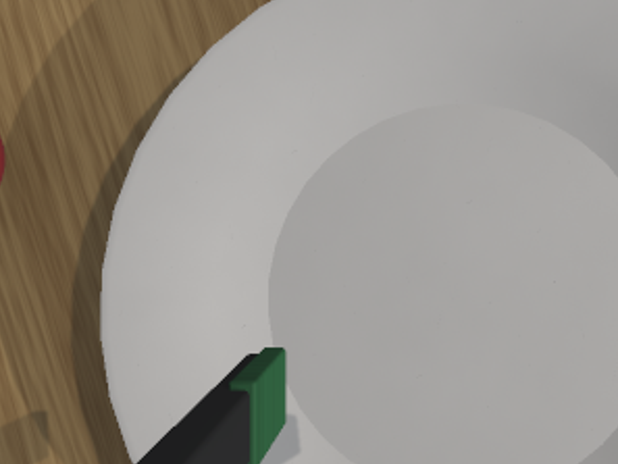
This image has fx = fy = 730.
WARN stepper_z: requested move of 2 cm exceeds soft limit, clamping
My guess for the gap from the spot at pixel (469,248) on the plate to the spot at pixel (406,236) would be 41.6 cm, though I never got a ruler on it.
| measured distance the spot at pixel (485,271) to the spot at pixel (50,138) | 18 cm |
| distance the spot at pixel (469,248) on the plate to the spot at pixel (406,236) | 2.4 cm |
